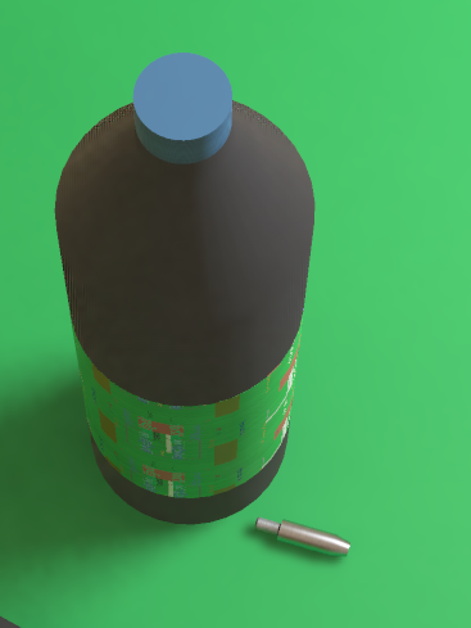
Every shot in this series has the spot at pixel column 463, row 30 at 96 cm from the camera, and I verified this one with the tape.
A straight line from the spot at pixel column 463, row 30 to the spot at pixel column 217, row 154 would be 38.4 cm long.
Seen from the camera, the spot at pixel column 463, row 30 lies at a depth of 96 cm.
